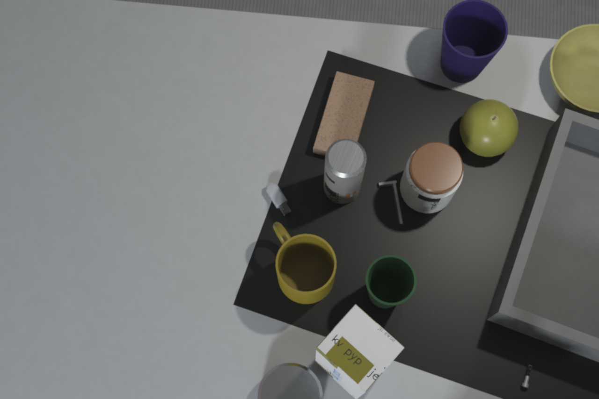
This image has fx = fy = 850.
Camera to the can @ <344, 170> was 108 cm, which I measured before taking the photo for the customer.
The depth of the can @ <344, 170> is 108 cm.
